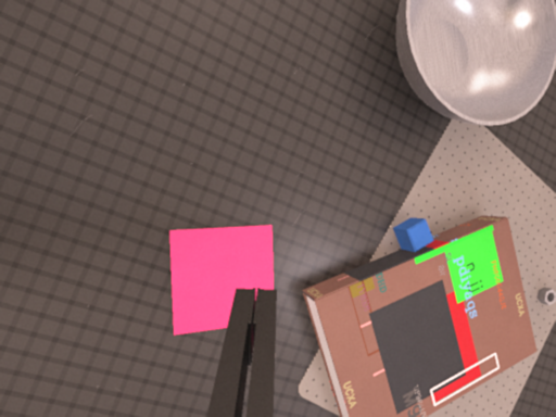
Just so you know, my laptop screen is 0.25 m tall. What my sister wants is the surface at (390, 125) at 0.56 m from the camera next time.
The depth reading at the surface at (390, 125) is 0.3 m.
